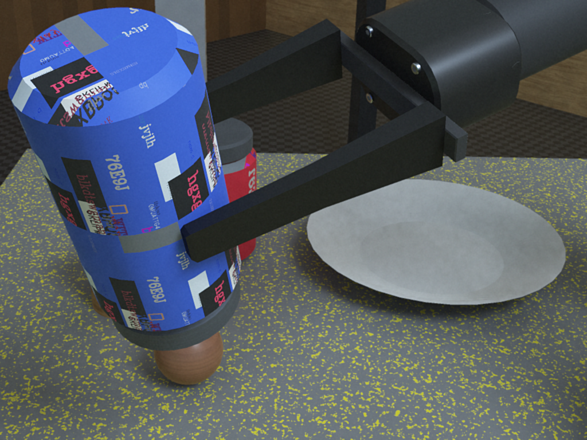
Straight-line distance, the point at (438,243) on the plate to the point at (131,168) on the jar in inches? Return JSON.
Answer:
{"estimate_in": 16.9}
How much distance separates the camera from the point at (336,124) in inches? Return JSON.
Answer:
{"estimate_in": 118.4}
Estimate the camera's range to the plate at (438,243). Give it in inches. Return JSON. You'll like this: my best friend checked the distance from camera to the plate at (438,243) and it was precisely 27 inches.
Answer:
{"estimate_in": 27}
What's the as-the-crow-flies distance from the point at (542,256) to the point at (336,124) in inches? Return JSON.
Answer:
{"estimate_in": 101.1}
